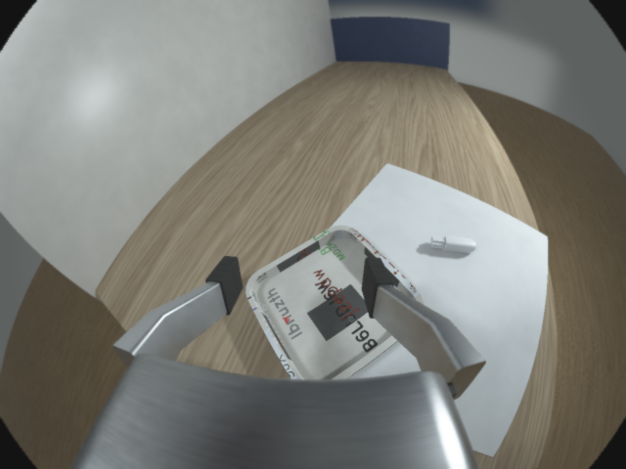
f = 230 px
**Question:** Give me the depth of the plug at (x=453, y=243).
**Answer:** around 21.5 cm

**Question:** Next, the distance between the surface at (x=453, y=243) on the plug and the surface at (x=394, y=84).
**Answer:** around 71.9 cm

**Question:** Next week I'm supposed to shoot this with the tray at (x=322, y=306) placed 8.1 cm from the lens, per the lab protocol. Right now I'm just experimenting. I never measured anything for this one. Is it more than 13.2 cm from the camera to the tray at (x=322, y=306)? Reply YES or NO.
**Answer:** YES

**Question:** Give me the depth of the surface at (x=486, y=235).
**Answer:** around 22.7 cm

